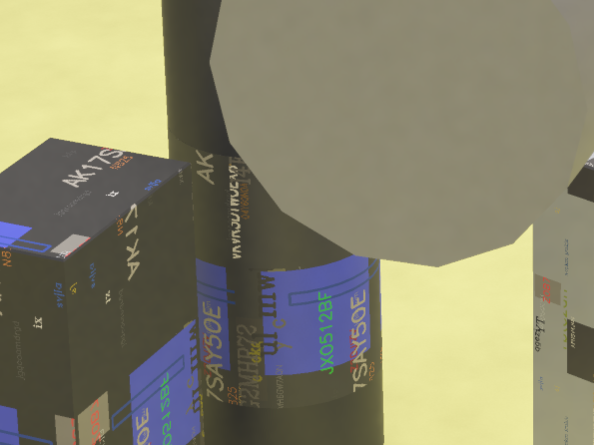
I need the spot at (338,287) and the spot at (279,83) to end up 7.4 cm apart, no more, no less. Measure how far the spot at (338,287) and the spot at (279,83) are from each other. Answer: That's roughly 52 cm.
